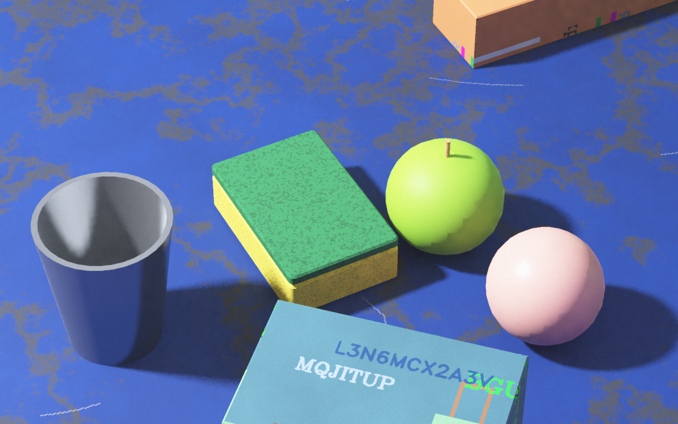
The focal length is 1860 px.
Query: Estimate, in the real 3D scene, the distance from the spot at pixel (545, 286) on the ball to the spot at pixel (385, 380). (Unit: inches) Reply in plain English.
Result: They're about 4.6 in apart.
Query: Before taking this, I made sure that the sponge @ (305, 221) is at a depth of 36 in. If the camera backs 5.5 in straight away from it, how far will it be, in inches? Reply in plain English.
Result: It works out to 41.5 in.
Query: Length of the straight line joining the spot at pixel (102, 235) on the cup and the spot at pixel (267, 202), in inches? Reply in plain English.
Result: I get 3.4 in.
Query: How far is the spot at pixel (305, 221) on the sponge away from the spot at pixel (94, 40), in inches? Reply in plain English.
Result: It comes to 8.6 in.
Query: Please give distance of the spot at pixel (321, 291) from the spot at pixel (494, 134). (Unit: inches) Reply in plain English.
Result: Straight line: 6.2 in.
